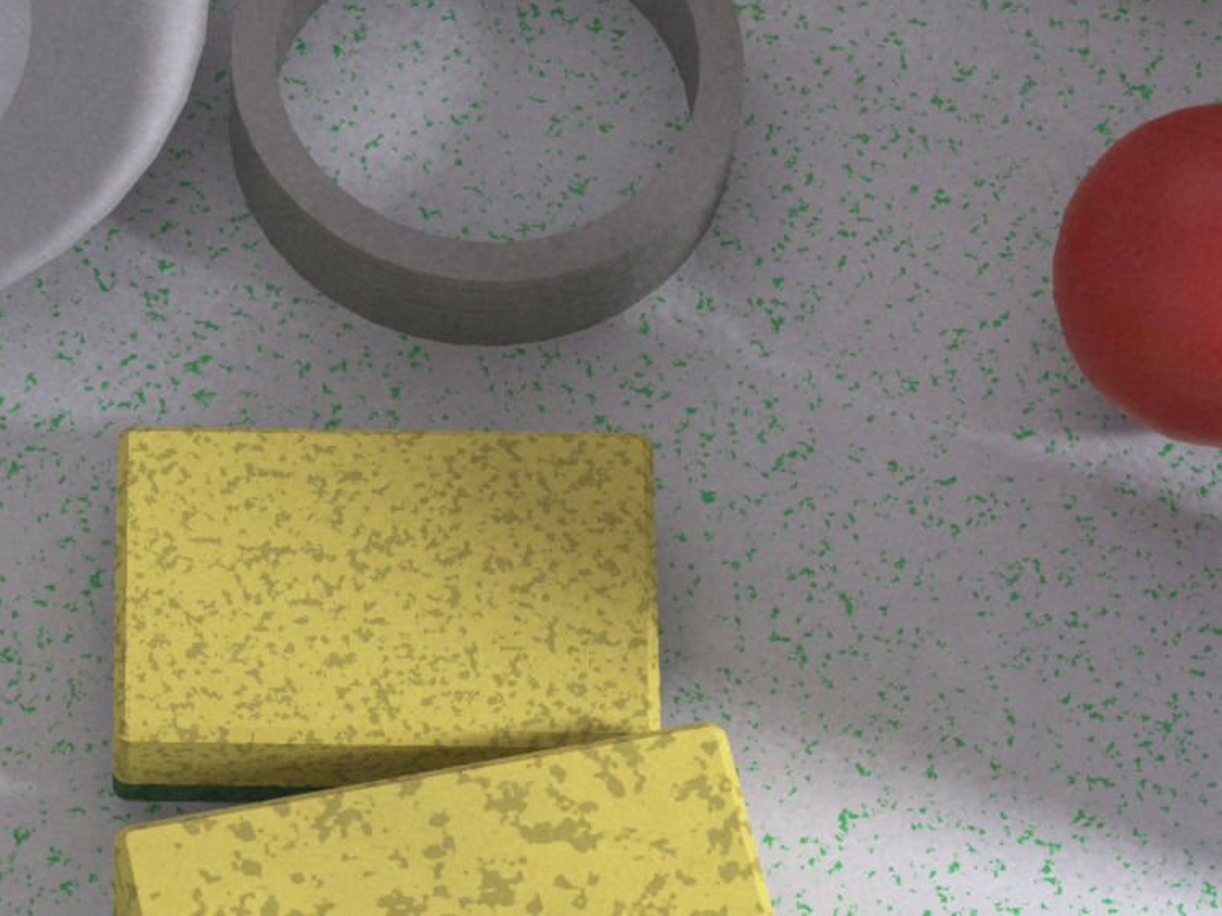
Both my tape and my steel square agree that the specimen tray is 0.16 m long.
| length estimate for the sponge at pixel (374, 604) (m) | 0.09 |
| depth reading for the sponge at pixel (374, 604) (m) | 1.32 |
